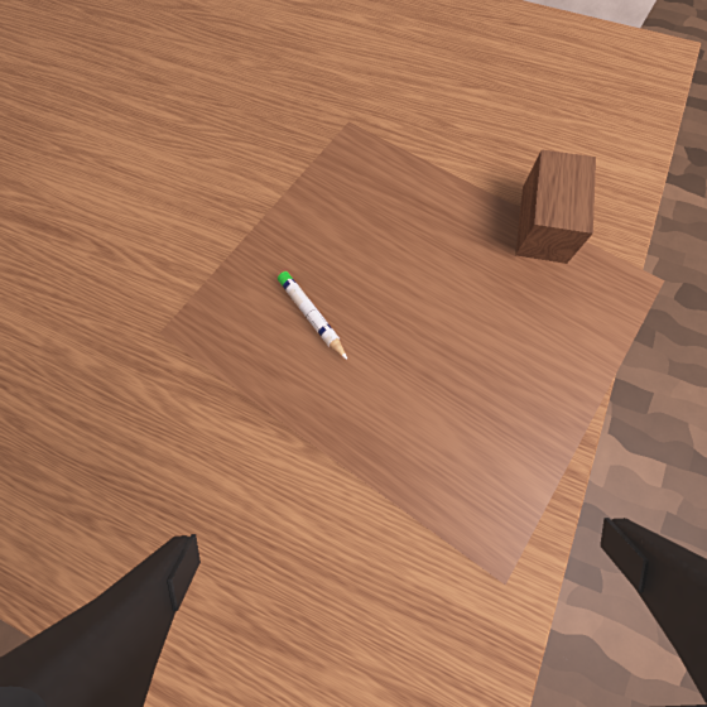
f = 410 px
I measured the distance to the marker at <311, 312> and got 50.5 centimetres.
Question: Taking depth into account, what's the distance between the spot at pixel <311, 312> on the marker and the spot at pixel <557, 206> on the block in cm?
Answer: Around 31.9 centimetres

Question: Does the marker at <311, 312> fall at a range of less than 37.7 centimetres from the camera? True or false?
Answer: False

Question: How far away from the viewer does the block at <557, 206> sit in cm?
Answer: Around 48.4 centimetres

